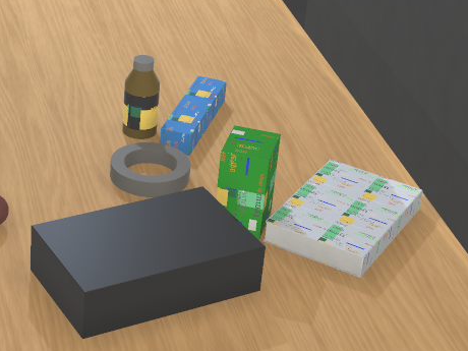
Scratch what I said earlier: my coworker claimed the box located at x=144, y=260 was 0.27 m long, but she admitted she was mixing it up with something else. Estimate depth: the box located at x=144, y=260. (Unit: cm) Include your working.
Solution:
True size ≈ 26.7 cm
Edges: (42, 285), (255, 236)
Size in pixels = √((255 − 42)² + (285 − 236)²) = 219 px
Focal length ≈ 1290 px
Depth = focal length × true size / size in pixels = 1290 × 26.7 / 219 = 157.3 cm
